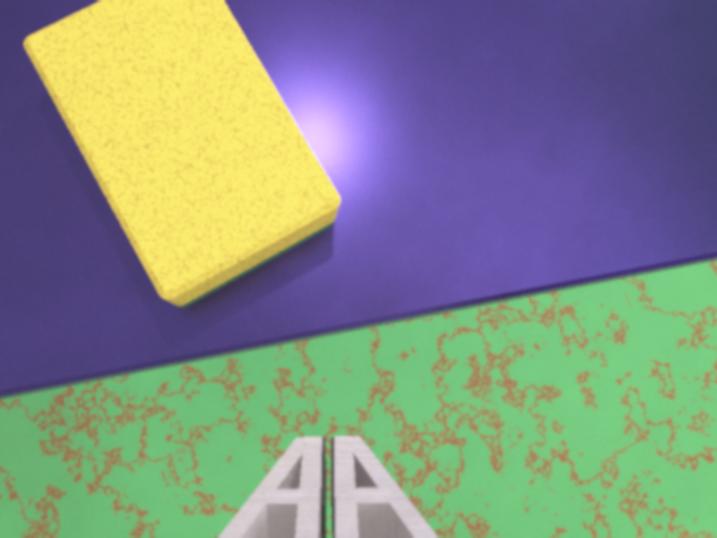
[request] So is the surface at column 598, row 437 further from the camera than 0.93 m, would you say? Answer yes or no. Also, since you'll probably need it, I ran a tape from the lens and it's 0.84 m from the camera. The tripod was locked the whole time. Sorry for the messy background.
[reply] No.
